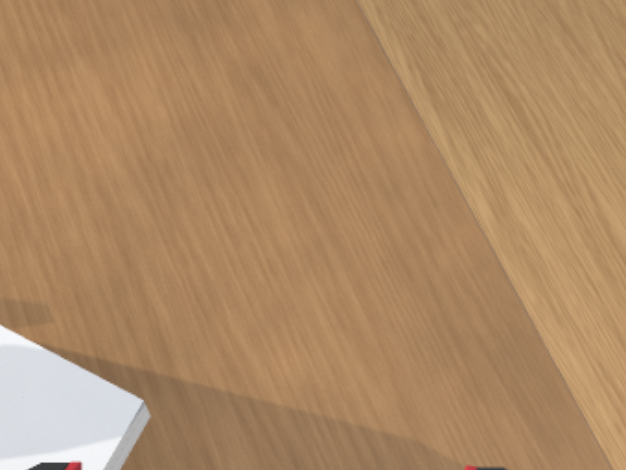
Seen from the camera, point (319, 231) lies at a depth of 22.6 centimeters.
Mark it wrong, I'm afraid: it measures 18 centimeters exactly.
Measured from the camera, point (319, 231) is 18 centimeters away.
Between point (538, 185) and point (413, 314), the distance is 75.8 centimeters.
